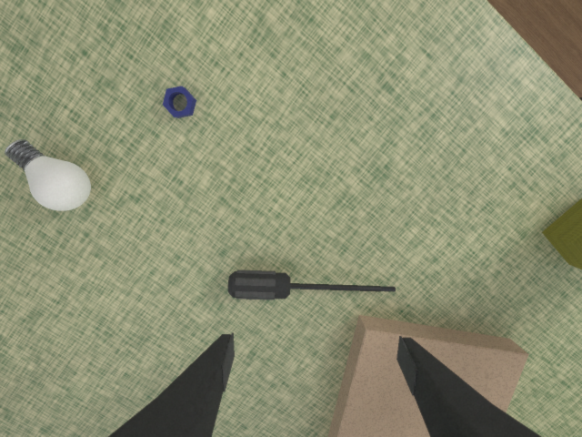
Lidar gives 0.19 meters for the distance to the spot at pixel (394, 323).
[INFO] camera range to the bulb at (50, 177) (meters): 0.147
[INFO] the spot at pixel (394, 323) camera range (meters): 0.19
